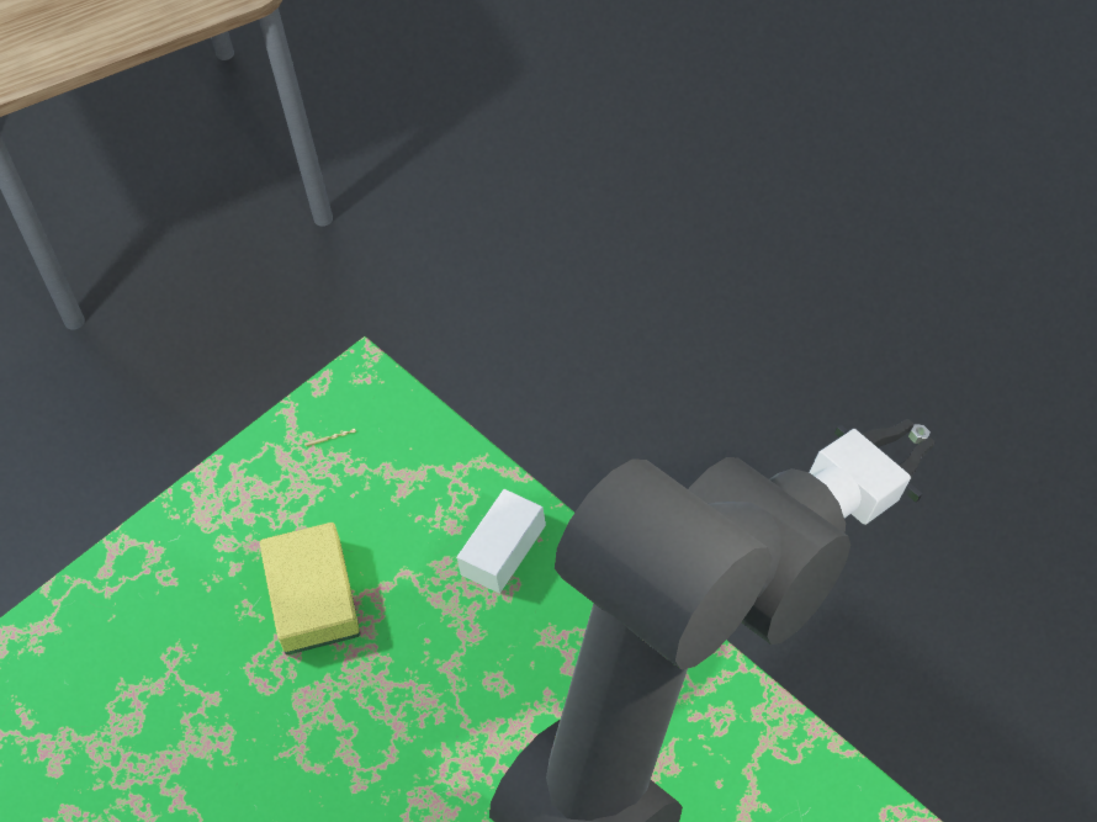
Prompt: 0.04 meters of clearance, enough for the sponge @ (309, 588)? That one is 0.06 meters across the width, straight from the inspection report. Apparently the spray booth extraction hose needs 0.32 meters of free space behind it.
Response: nope

